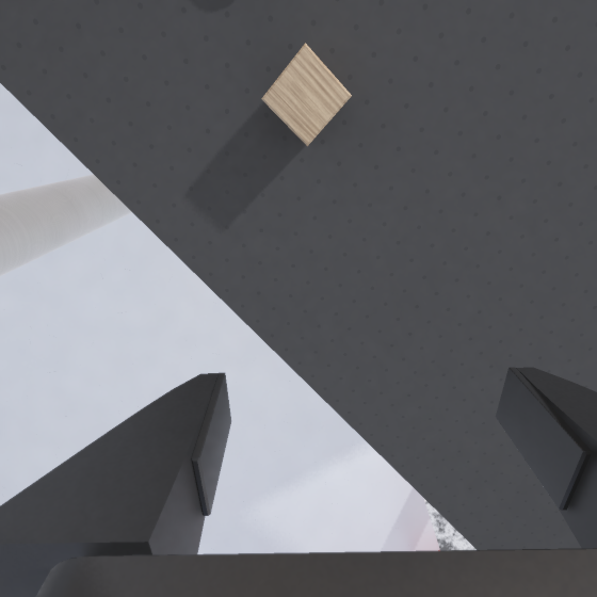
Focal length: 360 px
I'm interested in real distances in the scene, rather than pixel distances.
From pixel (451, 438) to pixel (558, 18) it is 8.4in.
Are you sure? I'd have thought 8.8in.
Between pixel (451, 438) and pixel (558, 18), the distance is 8.4in.
